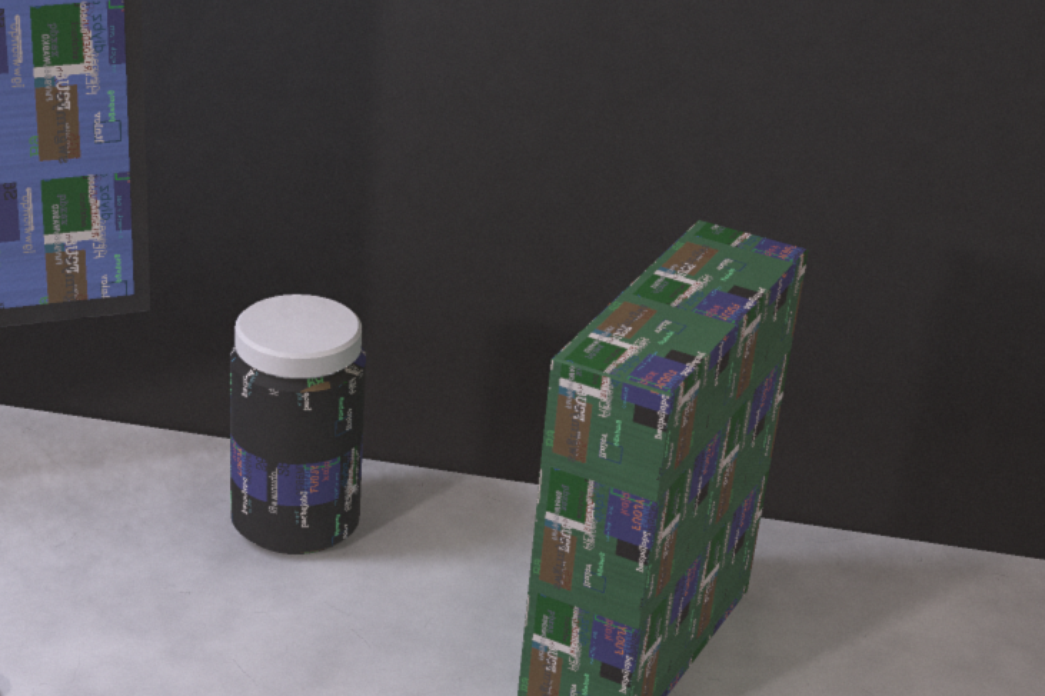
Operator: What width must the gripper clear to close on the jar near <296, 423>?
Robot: 6.9 cm
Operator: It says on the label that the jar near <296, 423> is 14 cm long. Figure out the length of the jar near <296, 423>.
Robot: 14 cm
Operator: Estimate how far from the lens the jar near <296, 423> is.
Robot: 108.9 cm
